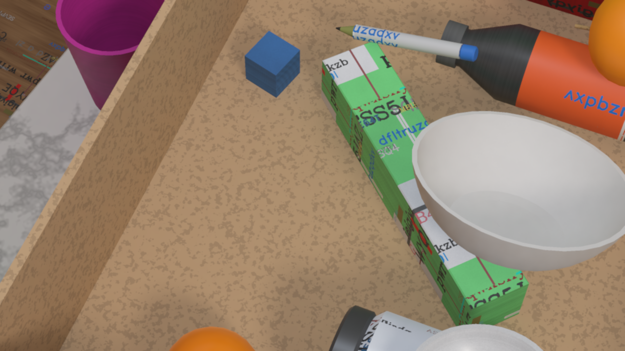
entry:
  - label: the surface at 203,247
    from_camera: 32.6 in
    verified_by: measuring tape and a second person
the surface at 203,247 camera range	32.6 in
